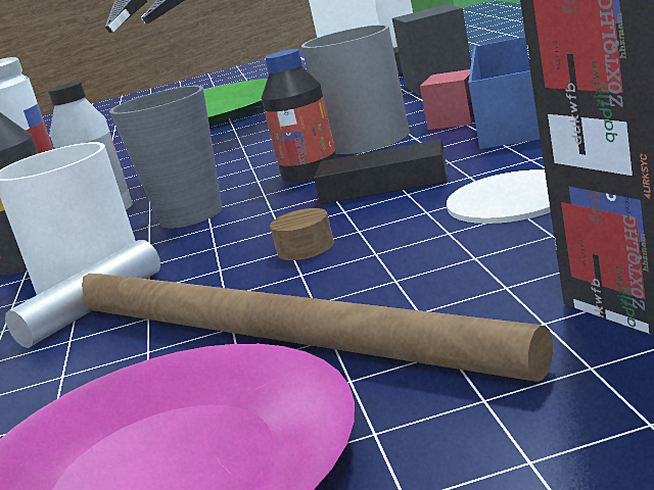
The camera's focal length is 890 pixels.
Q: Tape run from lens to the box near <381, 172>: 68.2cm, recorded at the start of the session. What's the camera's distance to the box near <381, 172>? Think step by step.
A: Depth = 68.2 cm, as given
So the depth is 68.2 cm.
